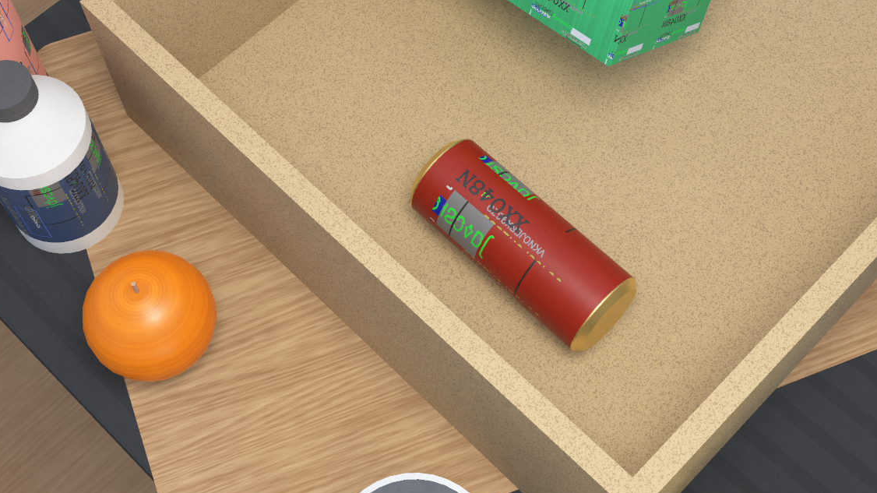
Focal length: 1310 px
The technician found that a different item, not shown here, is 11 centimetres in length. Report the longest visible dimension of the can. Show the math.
Depth ≈ 73.6 cm
Endpoints: (427, 163), (614, 323)
Apparent span = sqrt((614 - 427)^2 + (323 - 163)^2) = 246 px
Physical span = depth * apparent span / focal length = 73.6 * 246 / 1310 = 13.8 cm
